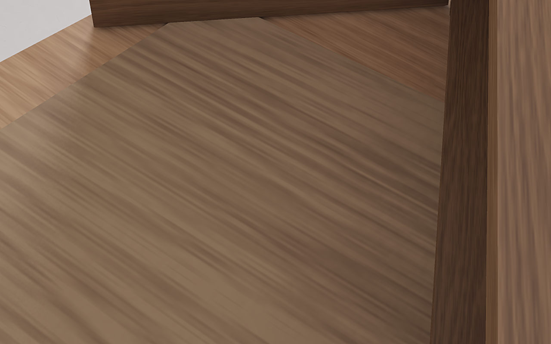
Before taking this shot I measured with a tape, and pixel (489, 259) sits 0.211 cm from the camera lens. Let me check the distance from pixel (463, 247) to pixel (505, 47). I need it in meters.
0.223 metres
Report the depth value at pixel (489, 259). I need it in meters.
Roughly 0.211 metres. The 0.211 cm figure must have the wrong number or unit.
